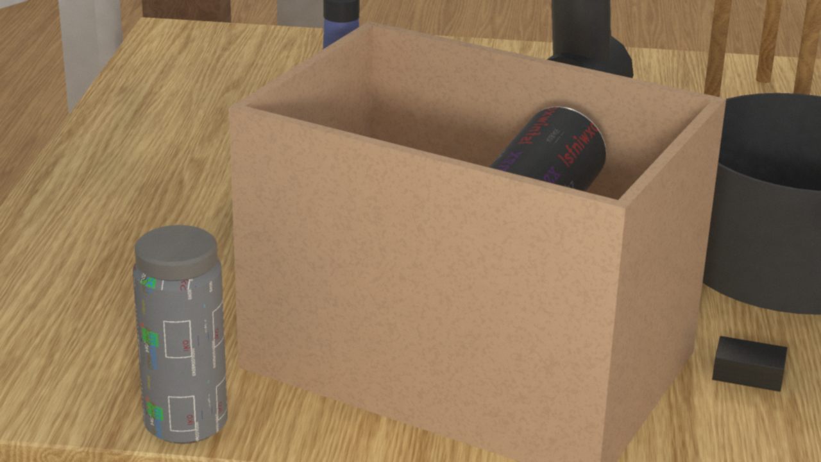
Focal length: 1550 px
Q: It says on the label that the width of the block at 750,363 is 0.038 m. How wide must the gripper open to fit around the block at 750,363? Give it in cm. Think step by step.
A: Real size ≈ 3.8 cm, as given
There's nothing to calculate: the width is 3.8 cm.
